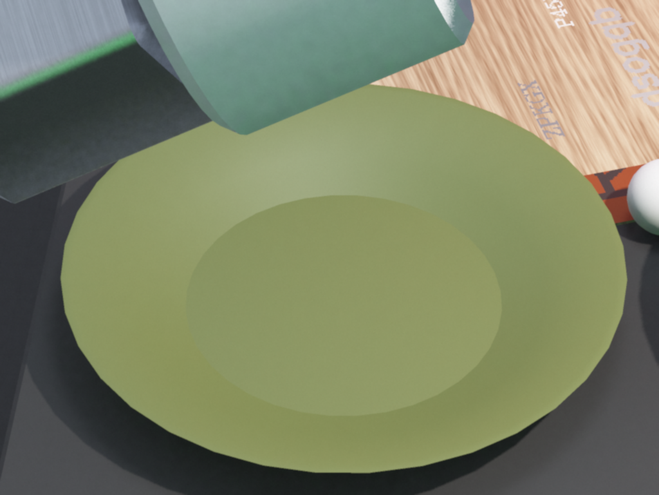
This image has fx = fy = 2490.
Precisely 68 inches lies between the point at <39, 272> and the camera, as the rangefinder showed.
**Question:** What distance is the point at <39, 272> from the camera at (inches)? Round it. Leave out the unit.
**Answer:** 68

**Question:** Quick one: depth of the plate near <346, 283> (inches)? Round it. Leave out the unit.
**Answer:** 27

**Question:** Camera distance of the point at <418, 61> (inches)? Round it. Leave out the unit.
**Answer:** 15

